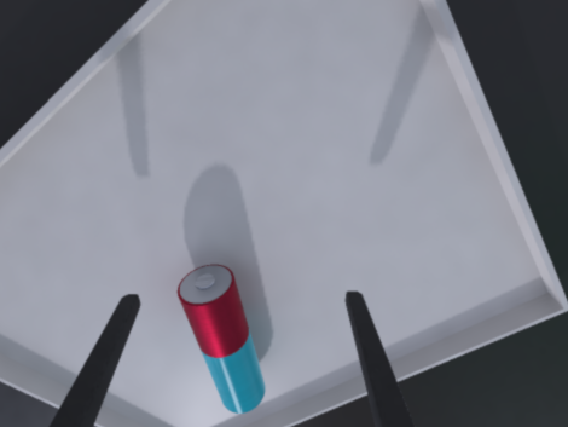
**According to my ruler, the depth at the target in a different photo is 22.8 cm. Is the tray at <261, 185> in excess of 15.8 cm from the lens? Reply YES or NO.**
NO

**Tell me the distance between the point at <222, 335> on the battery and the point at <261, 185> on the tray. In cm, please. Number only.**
5.6

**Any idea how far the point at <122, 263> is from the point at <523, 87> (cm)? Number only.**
14.8

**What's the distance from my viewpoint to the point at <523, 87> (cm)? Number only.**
11

